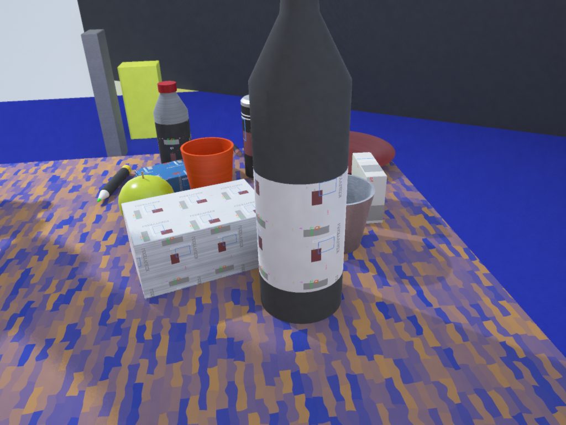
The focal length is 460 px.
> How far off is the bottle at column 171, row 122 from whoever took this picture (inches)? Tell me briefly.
Estimated at 29.6 inches.
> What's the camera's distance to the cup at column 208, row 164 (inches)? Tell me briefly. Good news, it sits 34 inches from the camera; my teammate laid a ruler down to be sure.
That's 34 inches.
